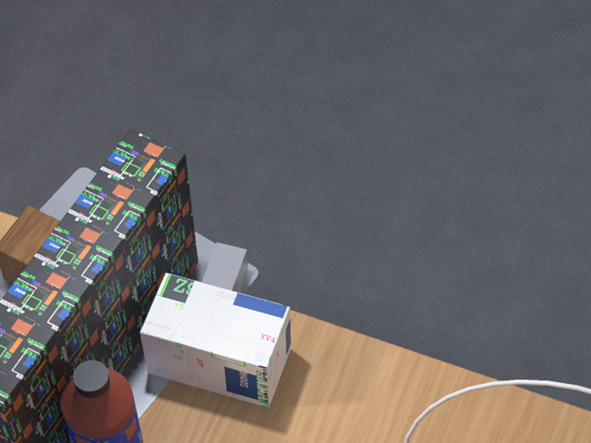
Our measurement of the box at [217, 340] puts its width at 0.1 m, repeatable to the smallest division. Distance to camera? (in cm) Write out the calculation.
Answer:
True size ≈ 10.0 cm (from the question)
Opposite edges: (145, 319), (286, 359)
Size in the image = √((286 − 145)² + (359 − 319)²) = 147 px
Focal length ≈ 1570 px
Distance from the camera = focal length × true size ÷ size in the image = 1570 × 10.0 ÷ 147 = 106.8 cm
